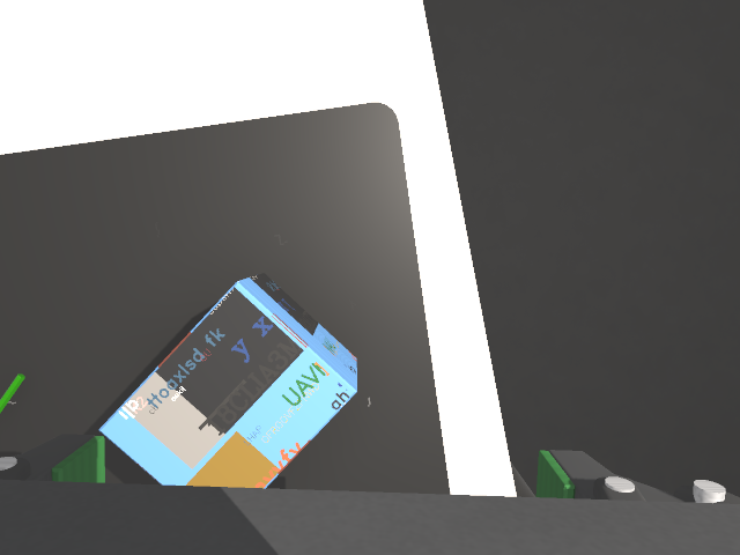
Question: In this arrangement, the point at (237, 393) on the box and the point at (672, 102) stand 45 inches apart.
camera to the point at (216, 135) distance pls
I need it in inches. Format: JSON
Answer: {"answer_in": 9}

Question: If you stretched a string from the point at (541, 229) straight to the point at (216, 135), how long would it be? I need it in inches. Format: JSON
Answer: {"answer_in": 36.1}

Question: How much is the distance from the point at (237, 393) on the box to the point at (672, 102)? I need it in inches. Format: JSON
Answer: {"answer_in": 45}

